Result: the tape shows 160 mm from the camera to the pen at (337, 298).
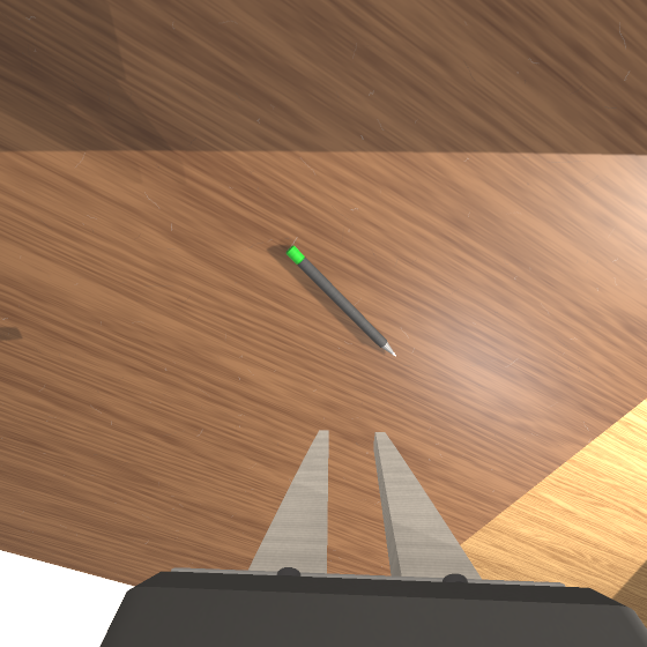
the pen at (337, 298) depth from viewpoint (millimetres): 160
